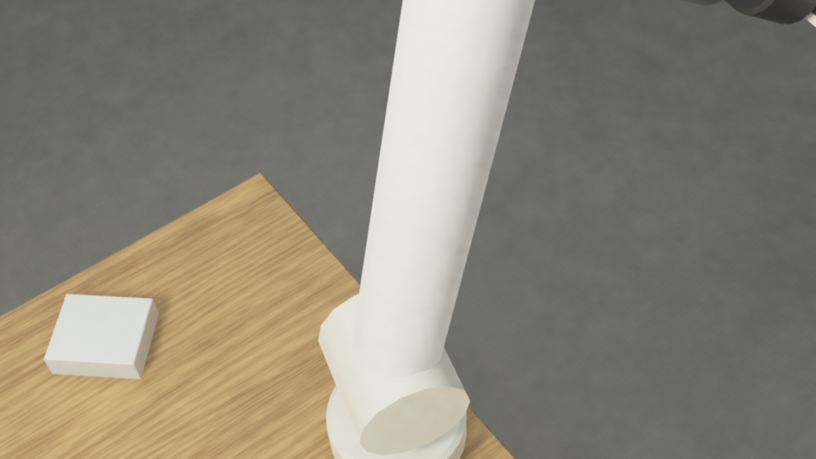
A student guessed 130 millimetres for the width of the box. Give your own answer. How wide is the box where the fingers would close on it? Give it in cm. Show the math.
Depth ≈ 82.2 cm
Edges: (52, 333), (151, 339)
Span in the image = sqrt((151 - 52)^2 + (339 - 333)^2) = 99 px
Focal length ≈ 1040 px
Actual span = depth * span in the image / focal length = 82.2 * 99 / 1040 = 7.8 cm
